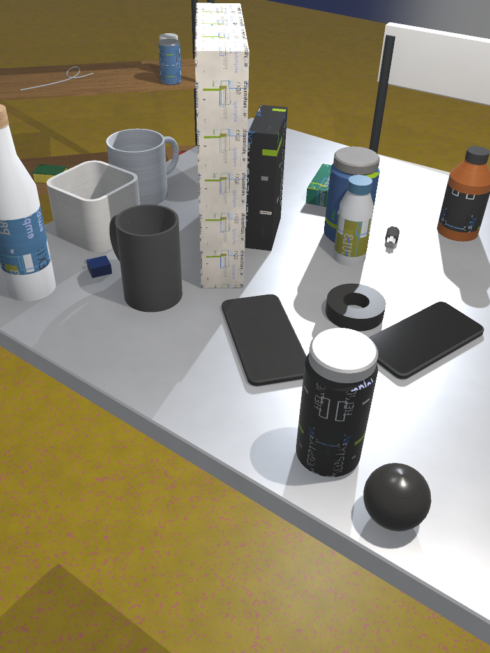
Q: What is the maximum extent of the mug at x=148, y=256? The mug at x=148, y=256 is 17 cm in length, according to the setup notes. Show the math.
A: Actual size = 17.0 cm, as given
So the length is 17.0 cm.
